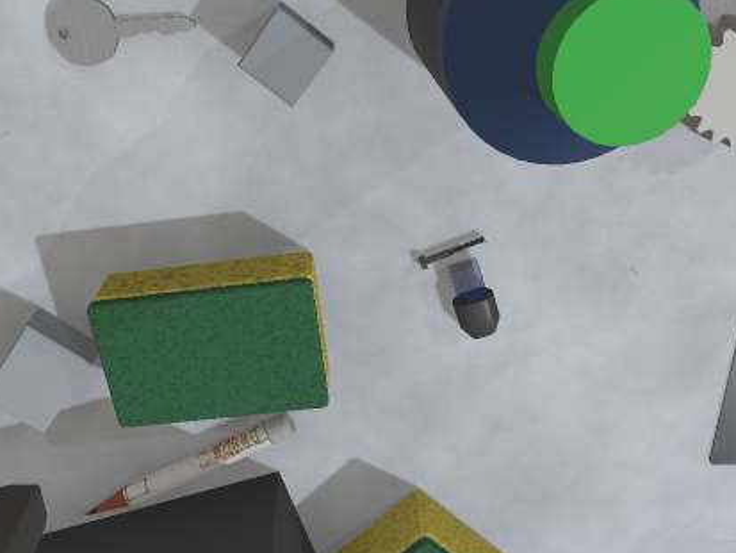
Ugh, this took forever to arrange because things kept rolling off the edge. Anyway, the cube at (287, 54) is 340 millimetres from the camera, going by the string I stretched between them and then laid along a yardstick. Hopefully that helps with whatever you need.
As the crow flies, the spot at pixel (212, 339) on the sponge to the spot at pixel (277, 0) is 166 millimetres.
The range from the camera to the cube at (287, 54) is 340 millimetres.
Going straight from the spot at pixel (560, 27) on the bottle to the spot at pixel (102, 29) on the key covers 237 millimetres.
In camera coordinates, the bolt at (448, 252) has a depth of 410 millimetres.
